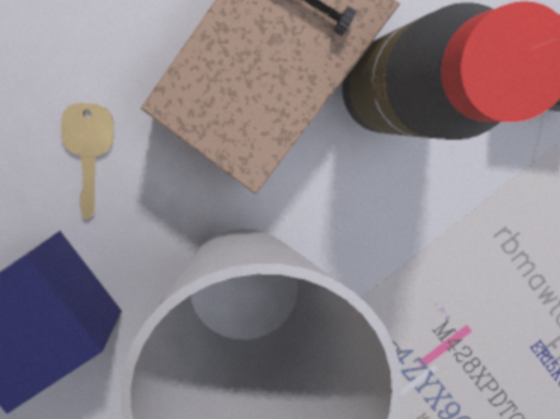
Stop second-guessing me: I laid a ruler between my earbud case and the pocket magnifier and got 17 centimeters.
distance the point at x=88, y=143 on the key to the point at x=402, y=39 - 14.2 centimeters
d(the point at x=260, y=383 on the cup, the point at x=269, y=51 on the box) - 13.4 centimeters
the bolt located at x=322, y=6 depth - 19.9 centimeters
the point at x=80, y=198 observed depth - 25.1 centimeters
